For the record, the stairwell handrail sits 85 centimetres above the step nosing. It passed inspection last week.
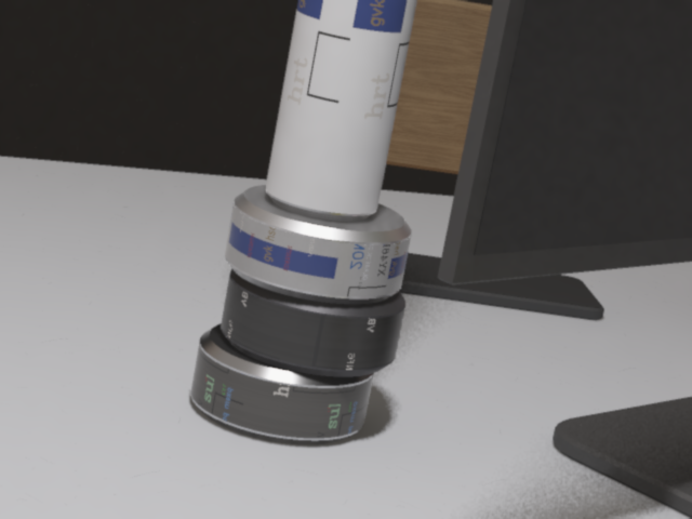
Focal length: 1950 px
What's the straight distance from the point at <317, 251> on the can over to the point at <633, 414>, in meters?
0.225

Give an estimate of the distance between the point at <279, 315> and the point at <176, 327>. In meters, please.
0.168

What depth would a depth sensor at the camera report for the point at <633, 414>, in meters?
1.009

